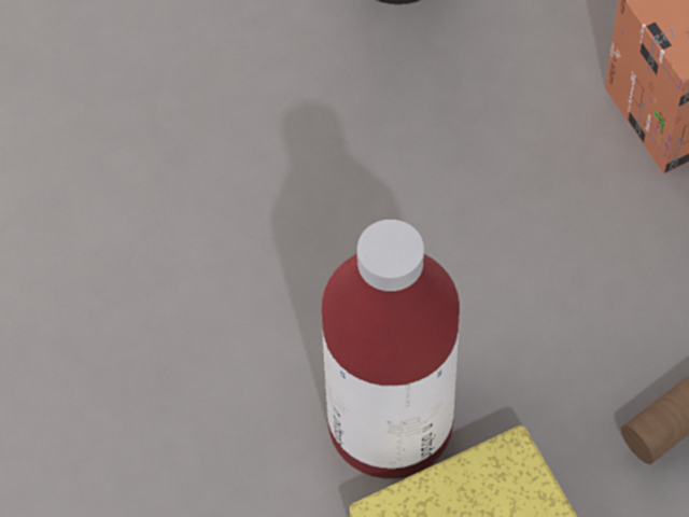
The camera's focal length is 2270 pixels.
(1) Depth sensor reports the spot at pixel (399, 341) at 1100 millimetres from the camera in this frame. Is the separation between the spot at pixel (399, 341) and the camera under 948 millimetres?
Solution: No
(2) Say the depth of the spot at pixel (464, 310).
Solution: 1279 millimetres
